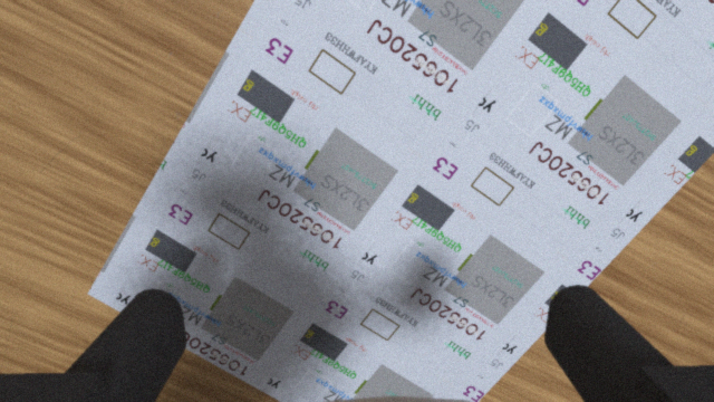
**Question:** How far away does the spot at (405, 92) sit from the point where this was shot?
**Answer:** 195 mm

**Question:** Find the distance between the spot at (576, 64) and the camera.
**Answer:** 191 mm

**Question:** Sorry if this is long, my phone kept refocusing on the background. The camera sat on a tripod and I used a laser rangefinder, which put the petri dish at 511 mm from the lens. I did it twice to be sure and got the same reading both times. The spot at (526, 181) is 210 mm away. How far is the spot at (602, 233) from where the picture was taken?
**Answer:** 217 mm

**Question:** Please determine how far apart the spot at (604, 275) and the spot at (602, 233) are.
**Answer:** 23 mm

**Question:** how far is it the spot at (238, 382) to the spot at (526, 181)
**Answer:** 190 mm

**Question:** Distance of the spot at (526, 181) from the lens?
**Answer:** 210 mm

